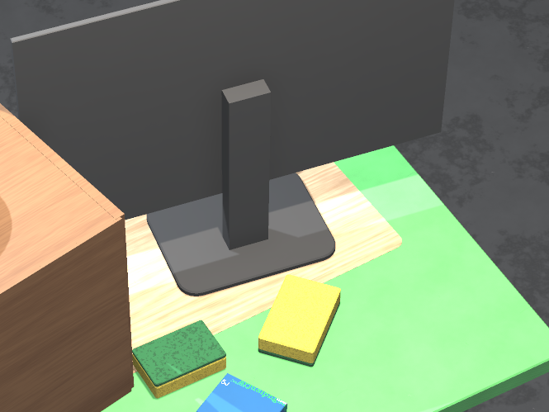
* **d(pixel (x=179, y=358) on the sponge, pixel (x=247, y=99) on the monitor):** 0.33 metres
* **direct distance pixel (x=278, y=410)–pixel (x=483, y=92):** 1.83 metres
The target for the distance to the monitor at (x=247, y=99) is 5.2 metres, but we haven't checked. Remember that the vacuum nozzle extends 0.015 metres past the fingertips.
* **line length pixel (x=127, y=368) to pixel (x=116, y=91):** 0.34 metres
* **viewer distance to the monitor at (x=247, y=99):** 2.66 metres
